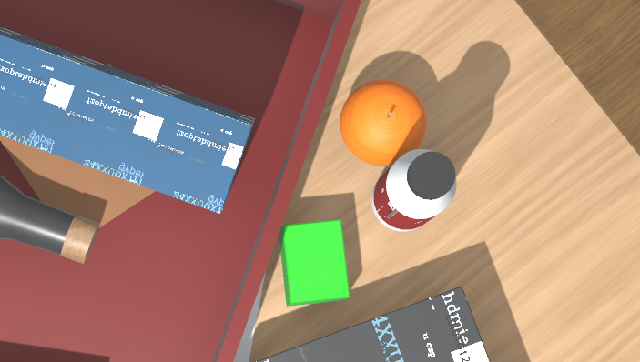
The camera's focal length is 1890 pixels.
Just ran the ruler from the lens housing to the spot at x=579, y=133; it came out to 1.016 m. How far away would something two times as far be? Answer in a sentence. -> It works out to 2.032 m.
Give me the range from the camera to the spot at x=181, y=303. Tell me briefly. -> Depth: 0.983 m.
